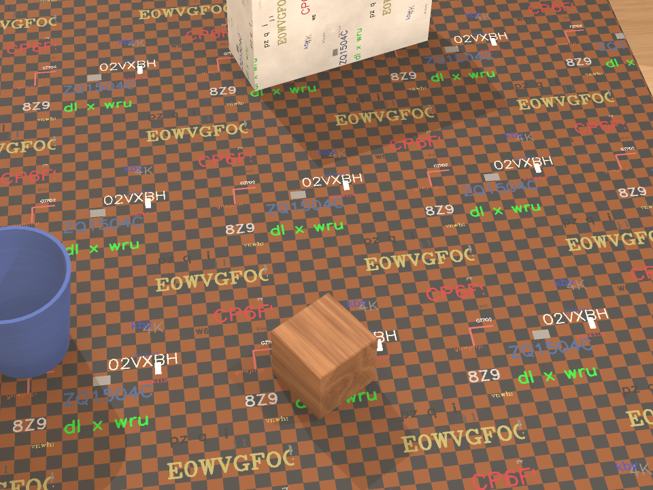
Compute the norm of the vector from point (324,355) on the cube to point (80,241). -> 24.6 centimeters
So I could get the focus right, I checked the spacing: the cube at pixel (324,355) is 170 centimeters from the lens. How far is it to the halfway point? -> 85 centimeters
